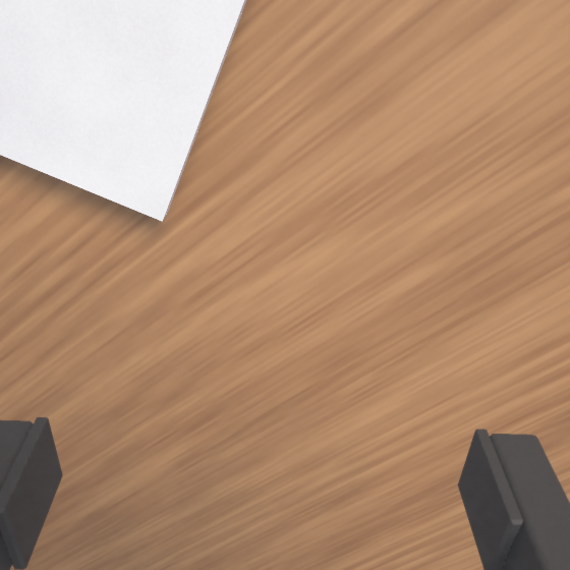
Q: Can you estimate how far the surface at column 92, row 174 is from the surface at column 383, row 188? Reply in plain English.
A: Straight line: 8 centimetres.
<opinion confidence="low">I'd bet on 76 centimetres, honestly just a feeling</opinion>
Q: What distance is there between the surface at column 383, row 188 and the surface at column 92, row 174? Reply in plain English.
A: About 8 centimetres, straight-line.
